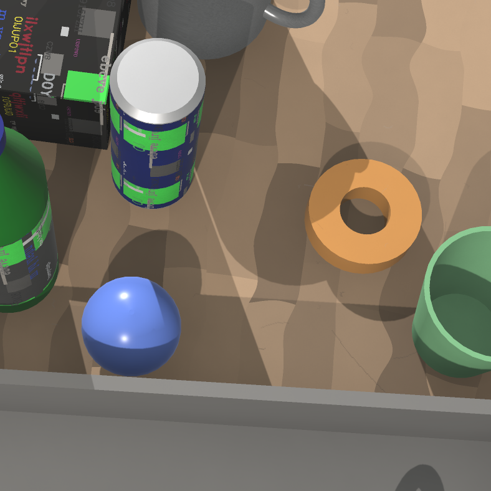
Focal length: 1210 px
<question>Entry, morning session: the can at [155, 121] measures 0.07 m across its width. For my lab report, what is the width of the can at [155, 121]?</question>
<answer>0.07 m</answer>
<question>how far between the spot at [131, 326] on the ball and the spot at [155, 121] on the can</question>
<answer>0.165 m</answer>
